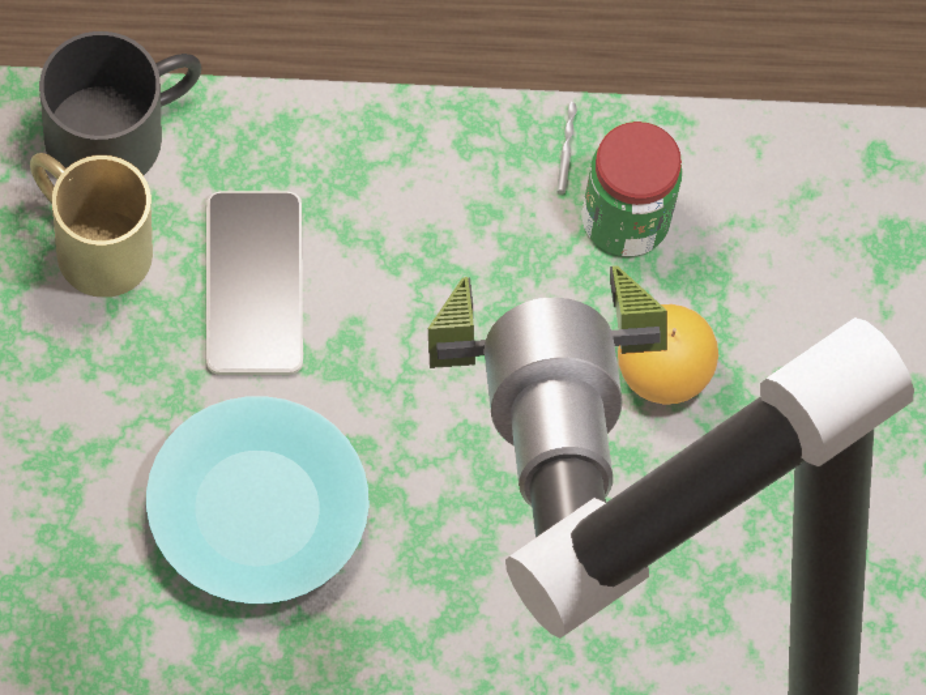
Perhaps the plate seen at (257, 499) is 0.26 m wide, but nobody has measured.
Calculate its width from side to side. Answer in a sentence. I'd estimate 0.15 m.
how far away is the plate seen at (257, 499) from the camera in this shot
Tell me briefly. Depth: 2.77 m.
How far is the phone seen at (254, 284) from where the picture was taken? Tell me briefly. Close to 2.83 m.
